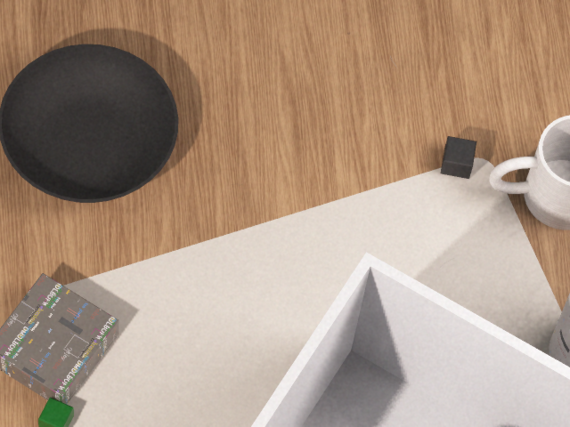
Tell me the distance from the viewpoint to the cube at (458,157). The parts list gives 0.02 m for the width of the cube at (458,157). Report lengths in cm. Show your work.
Physical size = 2.0 cm (from the question)
Edges: (444, 154), (473, 160)
Apparent size = sqrt((473 - 444)^2 + (160 - 154)^2) = 30 px
Focal length: about 2420 px
Depth = focal length * physical size / apparent size = 2420 * 2.0 / 30 = 161.3 cm
